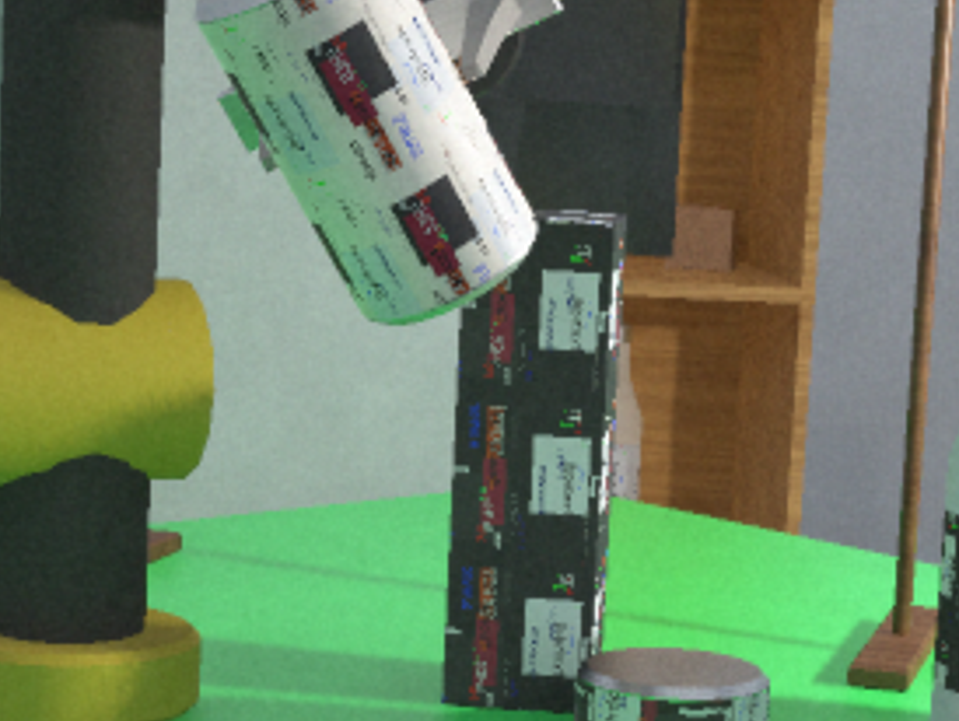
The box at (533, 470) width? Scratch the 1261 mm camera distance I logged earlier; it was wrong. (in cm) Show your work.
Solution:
Depth: about 120.9 cm
Edges: (456, 456), (609, 464)
Size in the image = sqrt((609 - 456)^2 + (464 - 456)^2) = 153 px
Focal length: about 2680 px
Actual size = depth * size in the image / focal length = 120.9 * 153 / 2680 = 6.9 cm
